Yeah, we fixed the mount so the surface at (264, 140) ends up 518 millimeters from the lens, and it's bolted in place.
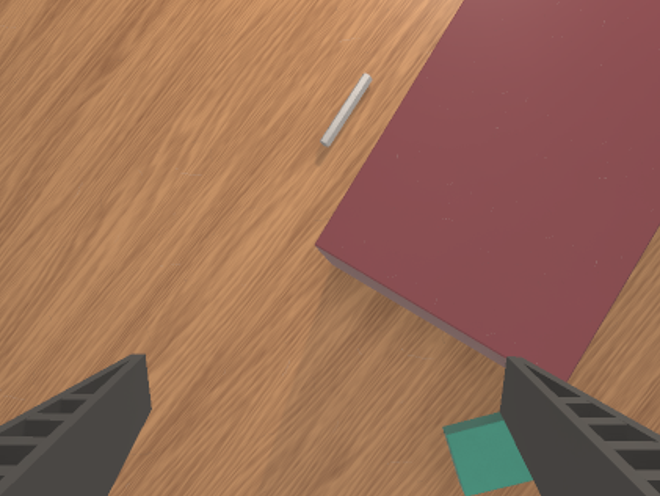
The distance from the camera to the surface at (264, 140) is 518 millimeters.
